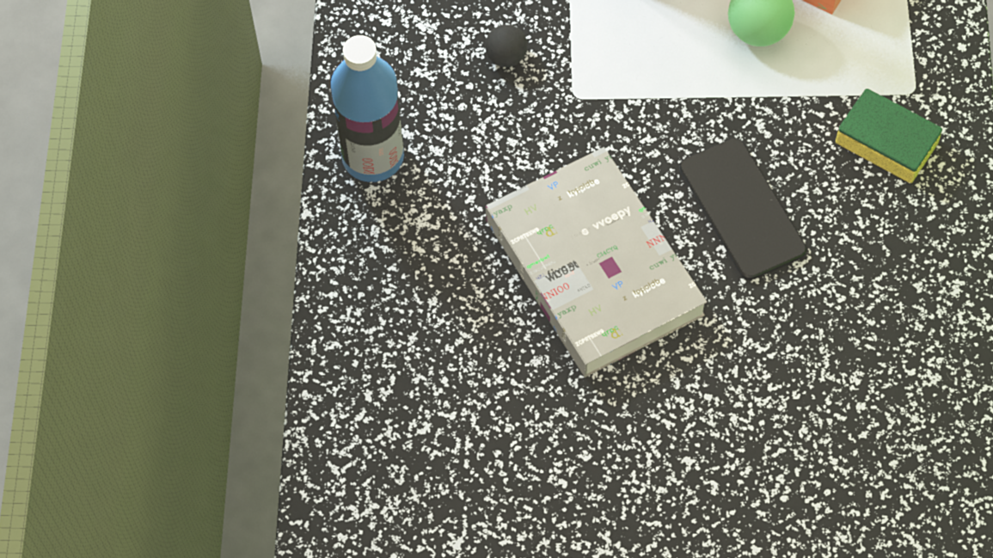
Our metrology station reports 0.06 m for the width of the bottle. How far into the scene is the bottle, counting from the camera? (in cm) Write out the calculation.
Real size ~ 6.0 cm (from the question)
Endpoints: (334, 113), (398, 104)
Apparent size = sqrt((398 - 334)**2 + (113 - 104)**2) = 65 px
Focal length ~ 2210 px
Distance from the camera = focal length * real size / apparent size = 2210 * 6.0 / 65 = 204.0 cm
